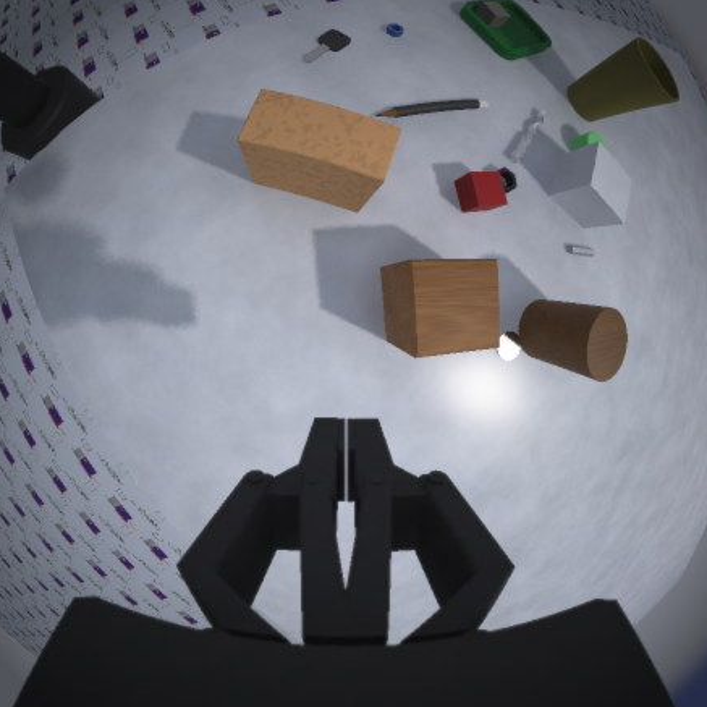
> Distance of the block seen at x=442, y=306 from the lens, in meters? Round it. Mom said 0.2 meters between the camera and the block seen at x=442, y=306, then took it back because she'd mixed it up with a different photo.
0.17 meters.
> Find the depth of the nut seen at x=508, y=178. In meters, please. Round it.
0.22 meters.
